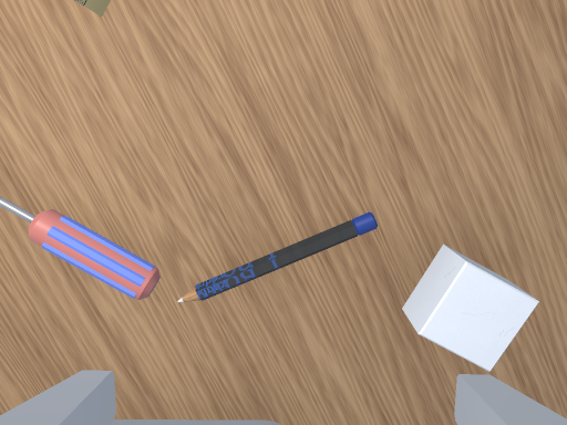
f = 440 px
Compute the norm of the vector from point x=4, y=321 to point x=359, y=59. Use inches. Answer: 8.8 inches
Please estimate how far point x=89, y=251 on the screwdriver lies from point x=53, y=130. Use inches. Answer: 2.4 inches
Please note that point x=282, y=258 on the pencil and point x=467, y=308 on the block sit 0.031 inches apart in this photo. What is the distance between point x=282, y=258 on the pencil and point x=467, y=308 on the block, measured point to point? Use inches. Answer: 0.031 inches can't be right. It looks like about 3.4 inches.
